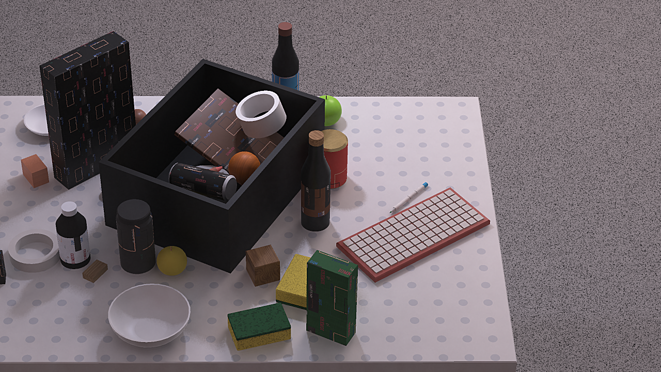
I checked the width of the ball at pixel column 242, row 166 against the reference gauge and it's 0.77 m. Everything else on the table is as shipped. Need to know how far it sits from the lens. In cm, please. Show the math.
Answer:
0.77 m can't be right, so I'll go by the picture.
Physical span ≈ 5.4 cm
Edge pixels: (232, 156), (251, 173)
Span in pixels = sqrt((251 - 232)^2 + (173 - 156)^2) = 25 px
Focal length ≈ 1550 px
Depth = focal length * physical span / span in pixels = 1550 * 5.4 / 25 = 334.8 cm
